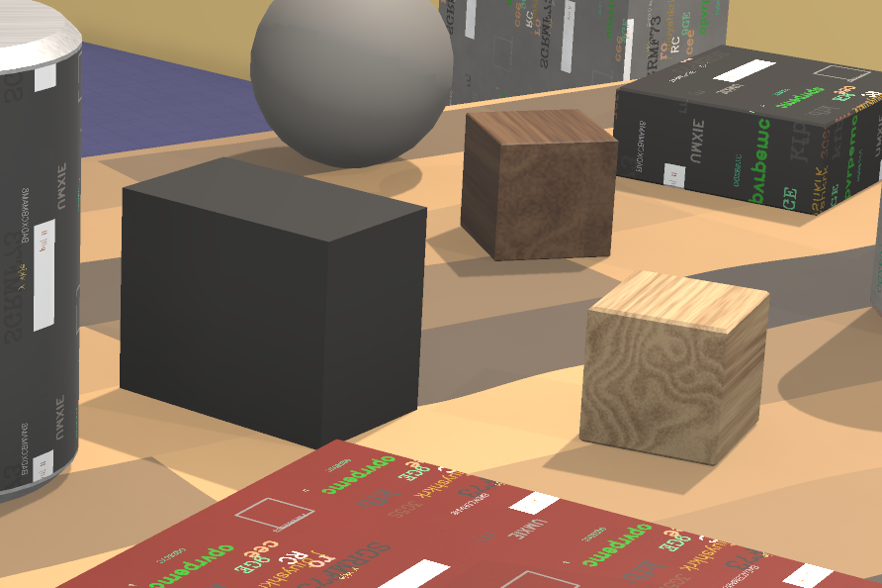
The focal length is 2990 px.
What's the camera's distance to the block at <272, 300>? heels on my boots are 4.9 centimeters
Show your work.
Real size ≈ 7.8 cm
Edge pixels: (121, 295), (421, 310)
Size in the image = sqrt((421 - 121)^2 + (310 - 295)^2) = 300 px
Depth = focal length * real size / size in the image = 2990 * 7.8 / 300 = 77.7 cm
